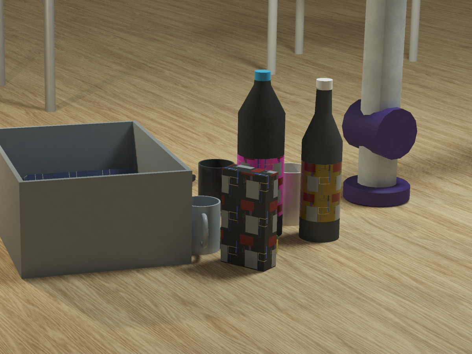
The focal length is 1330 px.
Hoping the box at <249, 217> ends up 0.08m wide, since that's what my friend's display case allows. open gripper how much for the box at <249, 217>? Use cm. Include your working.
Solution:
Distance from the camera ≈ 232.8 cm
Endpoints: (221, 216), (276, 218)
Size in pixels = √((276 - 221)² + (218 - 216)²) = 55 px
Physical size = distance from the camera · size in pixels / focal length = 232.8 · 55 / 1330 = 9.6 cm
